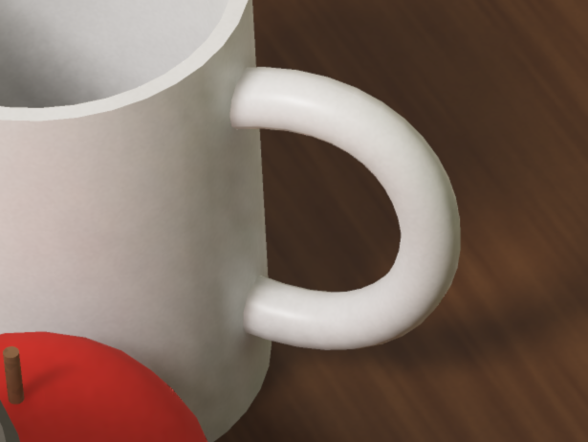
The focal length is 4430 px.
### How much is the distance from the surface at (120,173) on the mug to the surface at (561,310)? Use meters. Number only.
0.107

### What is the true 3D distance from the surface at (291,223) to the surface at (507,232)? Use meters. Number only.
0.039

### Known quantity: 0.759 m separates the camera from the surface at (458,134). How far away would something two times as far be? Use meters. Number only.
1.518

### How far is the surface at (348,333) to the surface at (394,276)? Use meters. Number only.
0.015

